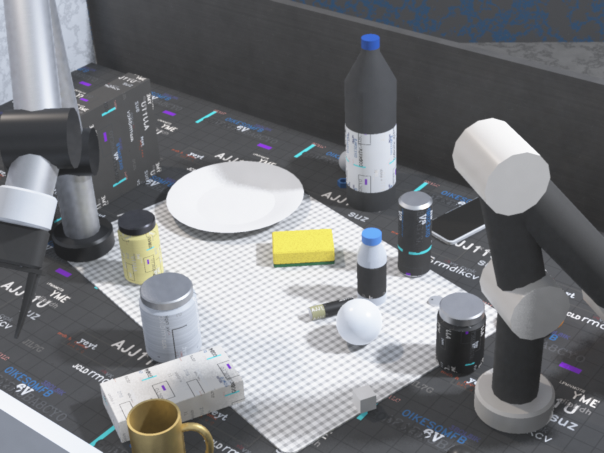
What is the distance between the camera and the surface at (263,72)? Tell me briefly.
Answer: 7.1 ft from the camera.
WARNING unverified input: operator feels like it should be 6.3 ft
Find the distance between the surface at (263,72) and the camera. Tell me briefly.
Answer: 7.1 ft or so.
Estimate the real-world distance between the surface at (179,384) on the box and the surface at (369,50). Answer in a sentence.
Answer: I'd say 2.1 ft.
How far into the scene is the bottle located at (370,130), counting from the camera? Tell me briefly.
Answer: Looks like 5.9 ft.
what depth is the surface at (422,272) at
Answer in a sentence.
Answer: That's 5.6 ft.
